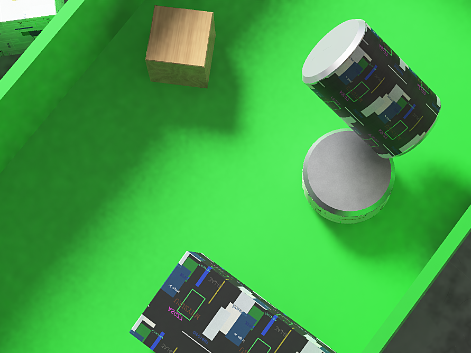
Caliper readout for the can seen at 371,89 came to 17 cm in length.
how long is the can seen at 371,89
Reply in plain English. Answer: The longest visible dimension of the can seen at 371,89 is 17 cm.
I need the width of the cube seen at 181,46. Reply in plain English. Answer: The true width of the cube seen at 181,46 is 8.1 cm.
